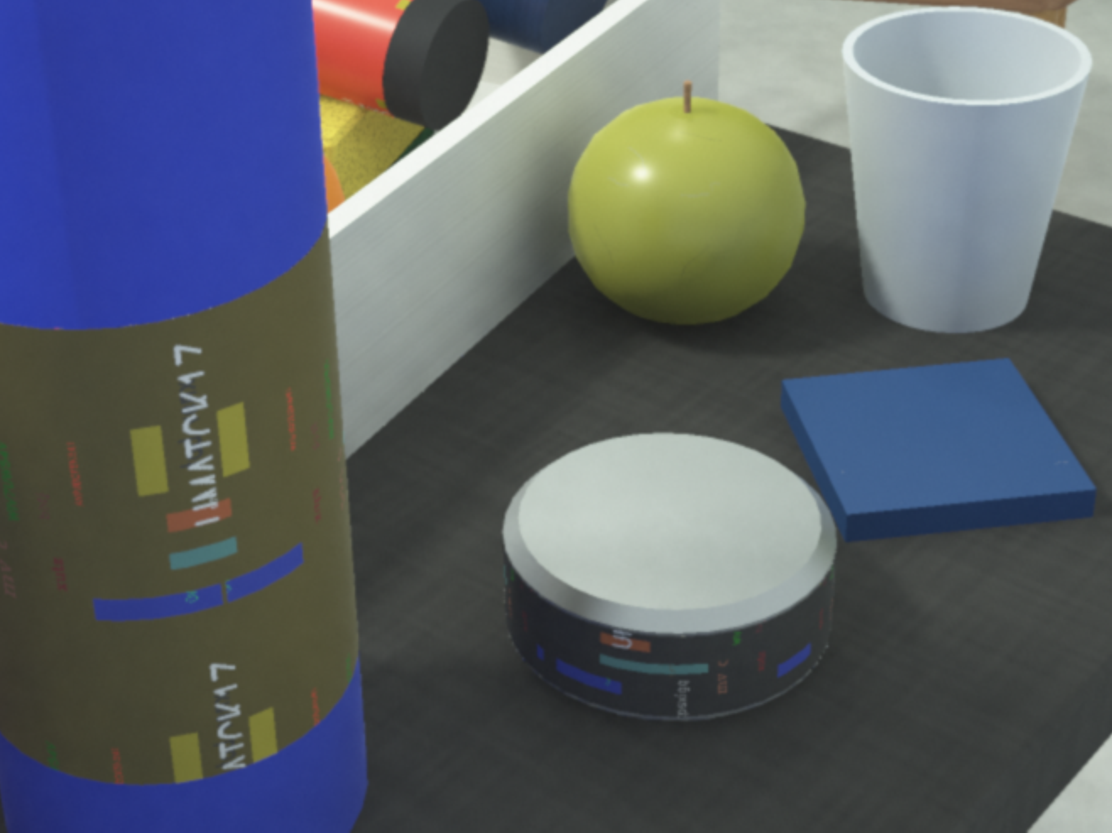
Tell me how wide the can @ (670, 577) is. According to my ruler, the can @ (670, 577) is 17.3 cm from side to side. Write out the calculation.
Real size = 17.3 cm (from the question)
No estimate is needed, so the answer is 17.3 cm.
